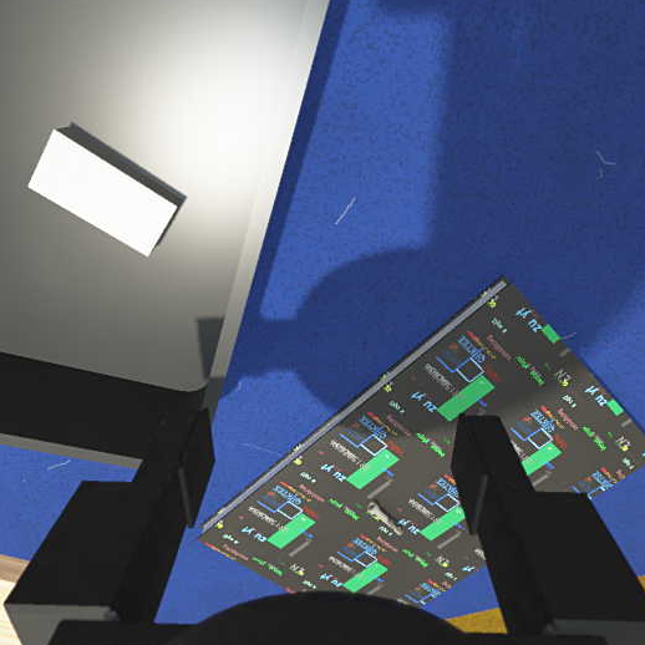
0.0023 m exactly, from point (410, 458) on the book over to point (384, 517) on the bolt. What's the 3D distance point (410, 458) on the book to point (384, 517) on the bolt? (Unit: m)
That 0.0023 m doesn't fit this picture. I'd estimate 0.038 m.

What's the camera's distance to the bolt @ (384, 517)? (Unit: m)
Roughly 0.252 m from the viewpoint.

